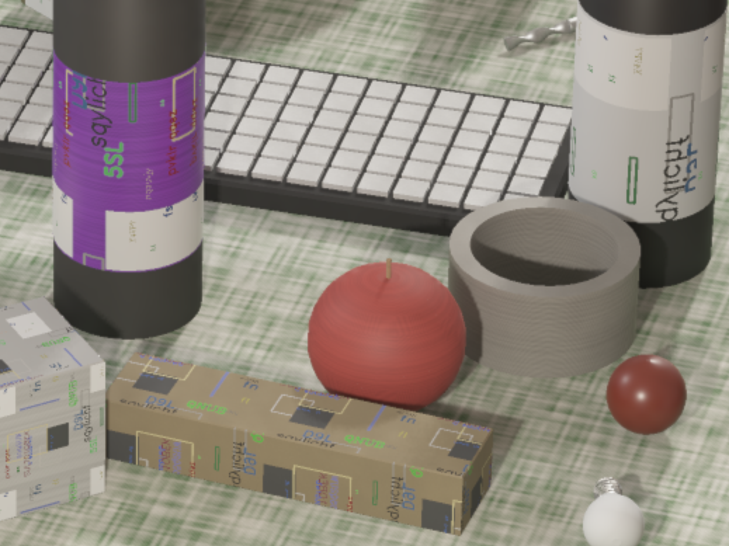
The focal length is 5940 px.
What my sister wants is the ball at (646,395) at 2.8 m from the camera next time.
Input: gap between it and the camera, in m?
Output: 2.91 m
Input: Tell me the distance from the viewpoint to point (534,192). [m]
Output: 3.1 m
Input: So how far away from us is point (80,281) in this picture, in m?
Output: 2.99 m
